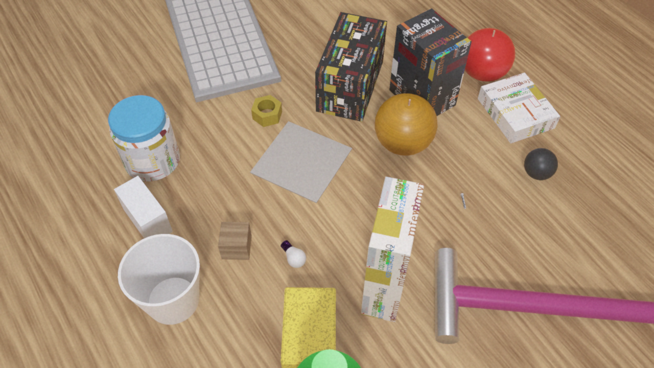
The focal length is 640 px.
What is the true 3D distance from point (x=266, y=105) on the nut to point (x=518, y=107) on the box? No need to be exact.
Just about 36 cm.
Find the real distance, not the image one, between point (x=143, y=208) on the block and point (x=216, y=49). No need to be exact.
31 cm or so.
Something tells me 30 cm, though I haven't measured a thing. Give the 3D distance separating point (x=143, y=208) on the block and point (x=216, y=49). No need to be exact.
About 31 cm.
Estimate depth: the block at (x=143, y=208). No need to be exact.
Approximately 78 cm.
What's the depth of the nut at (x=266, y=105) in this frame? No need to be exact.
Somewhere near 92 cm.
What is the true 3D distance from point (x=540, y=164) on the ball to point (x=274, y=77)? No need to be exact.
Close to 40 cm.
